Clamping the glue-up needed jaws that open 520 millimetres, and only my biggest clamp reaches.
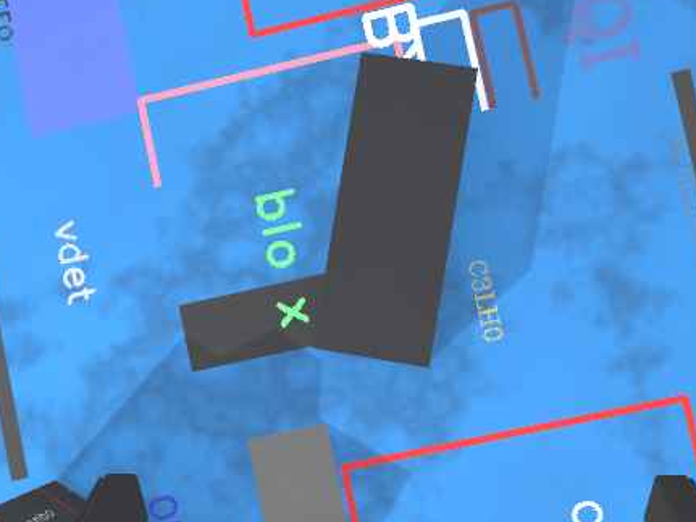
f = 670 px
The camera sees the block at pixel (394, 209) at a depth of 260 millimetres.
